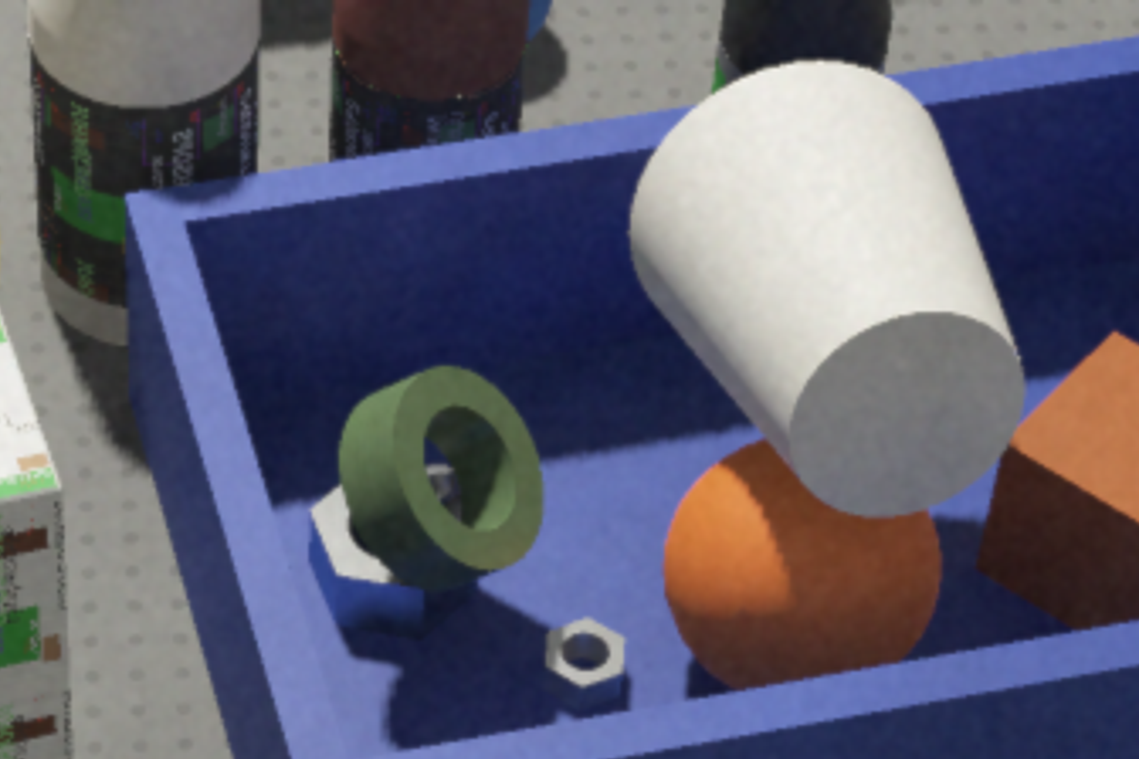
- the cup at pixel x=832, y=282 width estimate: 0.071 m
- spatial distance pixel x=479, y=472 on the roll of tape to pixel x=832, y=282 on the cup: 0.116 m
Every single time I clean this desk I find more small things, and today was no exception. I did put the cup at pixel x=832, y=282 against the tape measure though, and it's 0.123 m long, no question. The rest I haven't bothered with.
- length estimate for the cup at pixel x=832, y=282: 0.123 m
